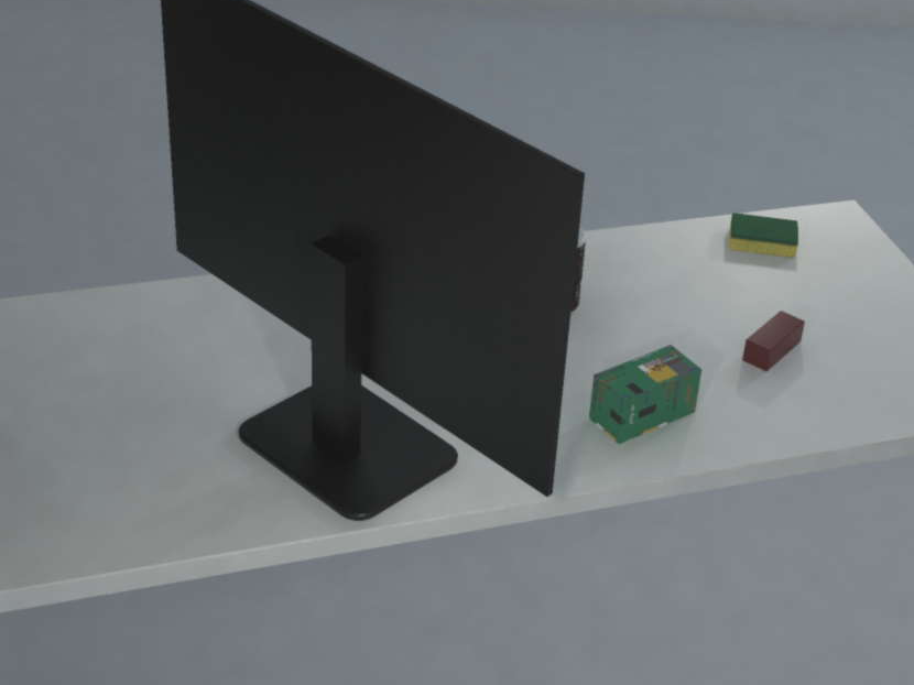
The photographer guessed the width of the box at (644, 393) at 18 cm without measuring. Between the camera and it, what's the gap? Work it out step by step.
Actual size ≈ 8.6 cm
Edges: (631, 360), (658, 426)
Size in the image = √((658 − 631)² + (426 − 360)²) = 71 px
Focal length ≈ 1620 px
Depth = focal length × actual size ÷ size in the image = 1620 × 8.6 ÷ 71 = 196.2 cm
